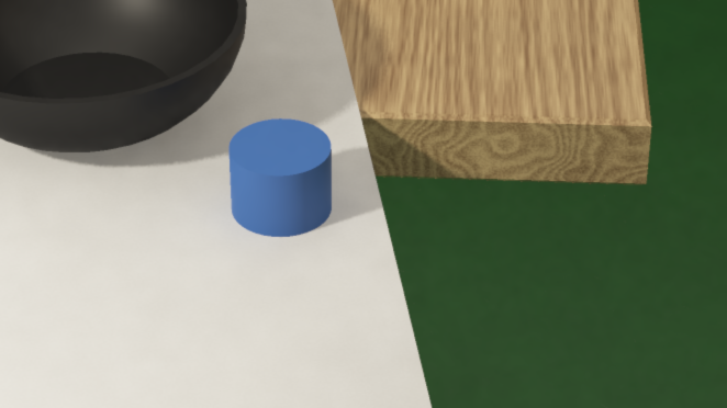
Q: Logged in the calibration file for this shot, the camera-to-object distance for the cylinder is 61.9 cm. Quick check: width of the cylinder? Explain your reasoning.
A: Distance from the camera = 61.9 cm (from the question)
Edges: (230, 177), (331, 177)
Apparent size = 331 - 230 = 101 px
Focal length: about 2120 px
Real size = distance from the camera * apparent size / focal length = 61.9 * 101 / 2120 = 2.9 cm
